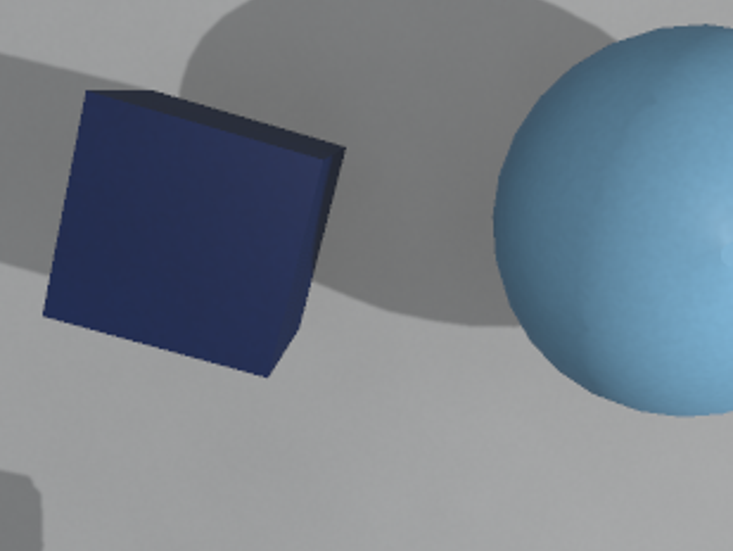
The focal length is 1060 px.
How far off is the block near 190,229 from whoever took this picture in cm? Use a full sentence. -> The range from the camera to the block near 190,229 is 11.8 centimetres.
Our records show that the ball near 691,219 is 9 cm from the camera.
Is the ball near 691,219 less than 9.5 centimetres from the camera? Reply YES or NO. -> YES
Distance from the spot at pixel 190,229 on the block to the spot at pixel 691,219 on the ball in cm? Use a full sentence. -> In the real scene, the spot at pixel 691,219 on the ball and the spot at pixel 190,229 on the block are separated by 5 centimetres, point to point.
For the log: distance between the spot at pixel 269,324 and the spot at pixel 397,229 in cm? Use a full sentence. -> The spot at pixel 269,324 and the spot at pixel 397,229 are 2.8 centimetres apart.
